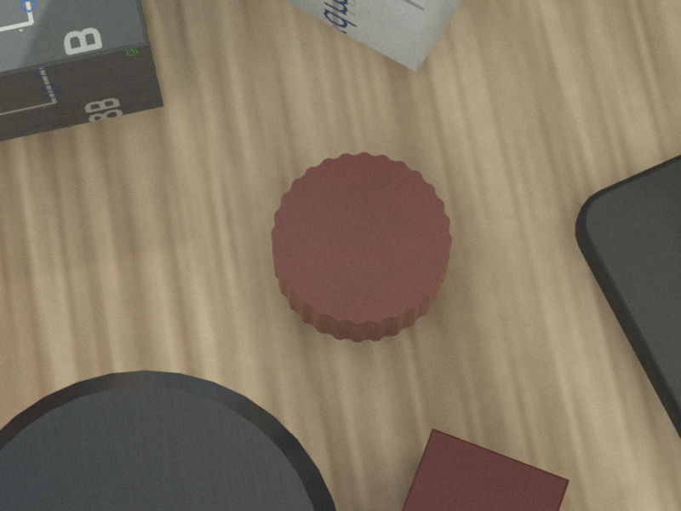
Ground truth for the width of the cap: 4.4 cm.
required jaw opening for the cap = 4.4 cm
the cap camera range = 40.3 cm
